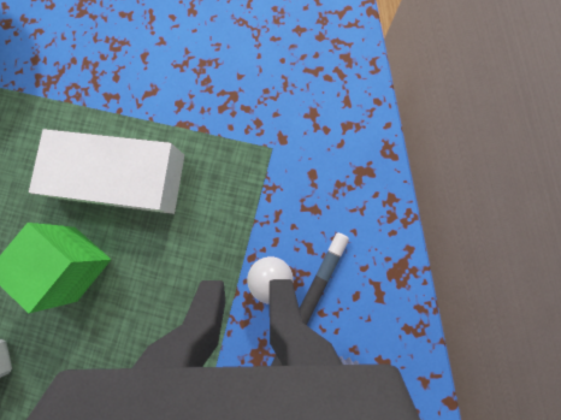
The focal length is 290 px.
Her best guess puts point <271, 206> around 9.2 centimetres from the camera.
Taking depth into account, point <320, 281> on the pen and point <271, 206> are 5.8 centimetres apart.
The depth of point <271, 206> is 19.4 centimetres.
